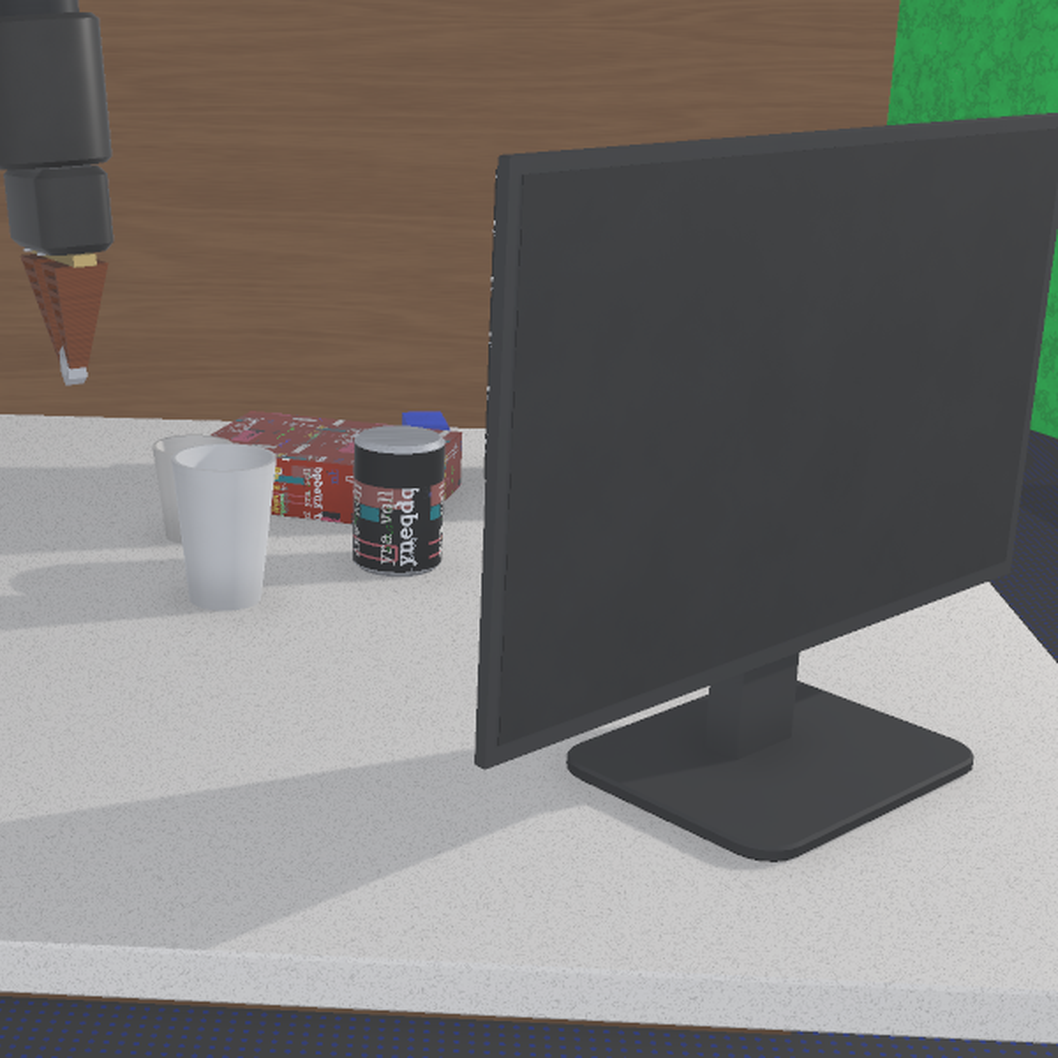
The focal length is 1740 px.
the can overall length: 12.2 centimetres
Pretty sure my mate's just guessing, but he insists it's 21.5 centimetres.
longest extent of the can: 12.2 centimetres
